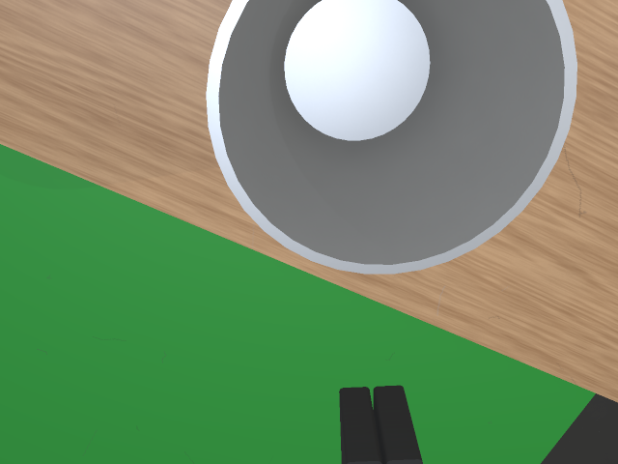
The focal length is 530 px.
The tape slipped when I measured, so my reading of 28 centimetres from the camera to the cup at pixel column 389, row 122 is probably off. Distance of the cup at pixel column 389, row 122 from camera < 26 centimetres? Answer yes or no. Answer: Yes
